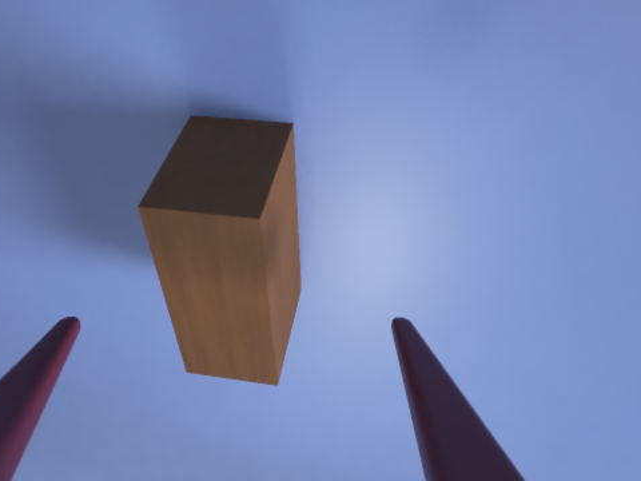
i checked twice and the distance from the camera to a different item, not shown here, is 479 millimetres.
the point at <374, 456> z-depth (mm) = 237
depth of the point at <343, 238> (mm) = 156
